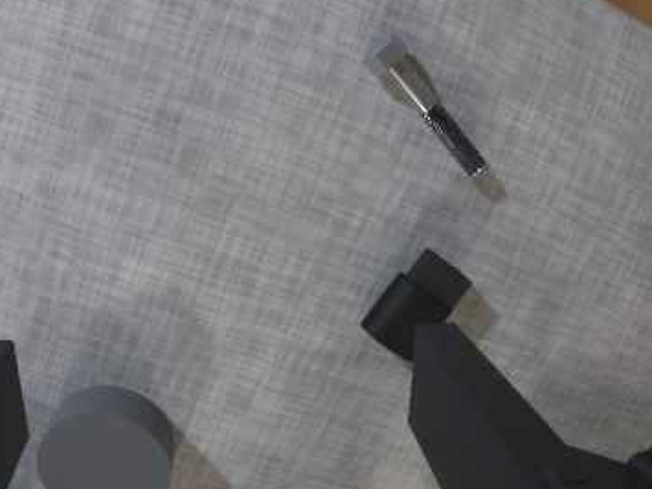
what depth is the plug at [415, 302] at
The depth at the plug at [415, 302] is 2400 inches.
About 8.7 inches, going by the photo. Is 2400 inches a typo?

